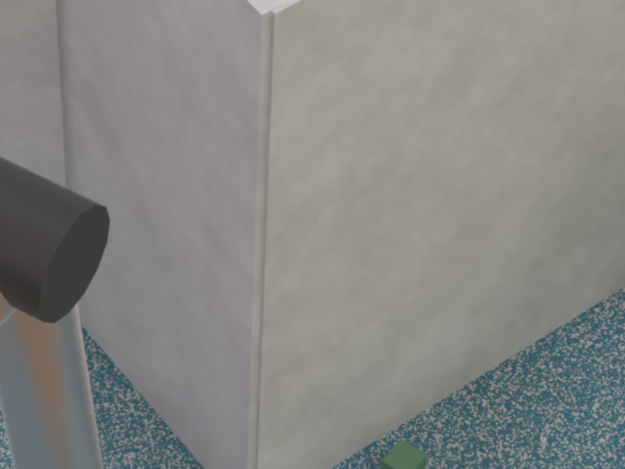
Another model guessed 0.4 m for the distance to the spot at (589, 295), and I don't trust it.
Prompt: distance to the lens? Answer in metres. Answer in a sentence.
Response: Its depth is about 2.32 m.

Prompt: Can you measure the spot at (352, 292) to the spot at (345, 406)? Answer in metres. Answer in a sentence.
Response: That's roughly 0.15 m.

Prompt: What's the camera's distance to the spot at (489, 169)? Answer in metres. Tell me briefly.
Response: Estimated at 2.05 m.

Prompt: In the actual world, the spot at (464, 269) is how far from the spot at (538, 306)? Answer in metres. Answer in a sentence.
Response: The distance is about 0.15 m.

